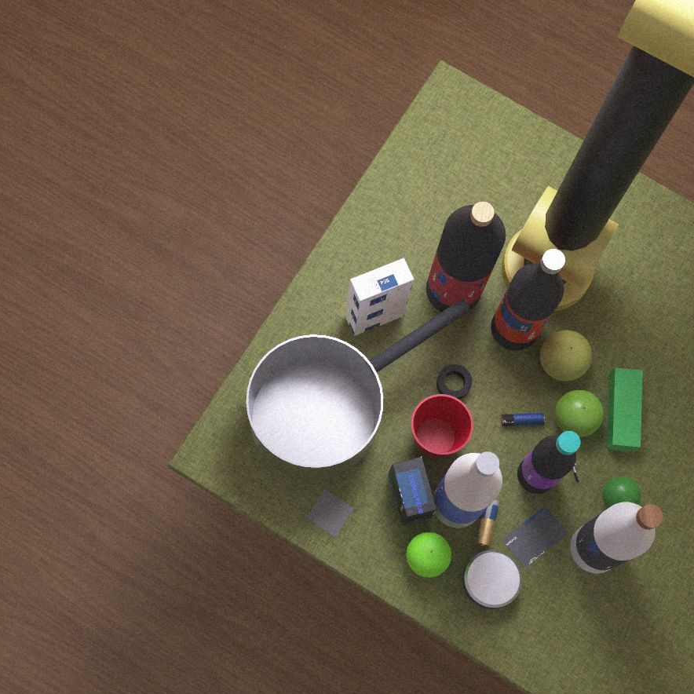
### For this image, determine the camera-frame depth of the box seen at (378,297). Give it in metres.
1.84 meters

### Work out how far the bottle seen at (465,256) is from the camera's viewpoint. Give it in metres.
1.77 meters

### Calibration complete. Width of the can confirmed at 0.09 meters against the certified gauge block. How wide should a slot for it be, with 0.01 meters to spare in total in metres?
0.1 meters

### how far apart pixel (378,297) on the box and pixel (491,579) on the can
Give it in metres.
0.48 meters

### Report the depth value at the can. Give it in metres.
2 meters

